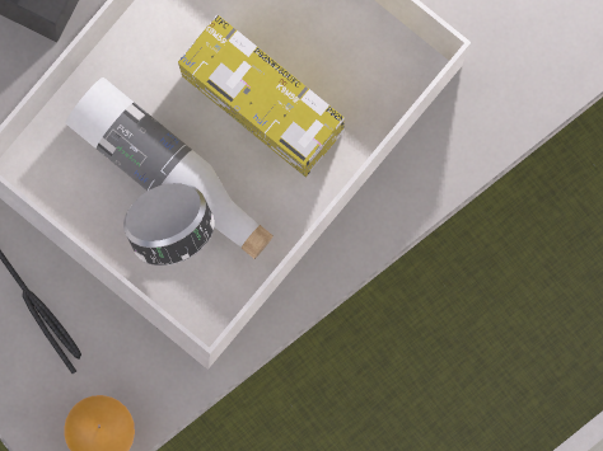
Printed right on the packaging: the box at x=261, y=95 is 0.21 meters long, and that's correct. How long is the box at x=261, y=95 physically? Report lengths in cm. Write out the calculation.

True span = 21.0 cm (as stated)
Answer: 21.0 cm
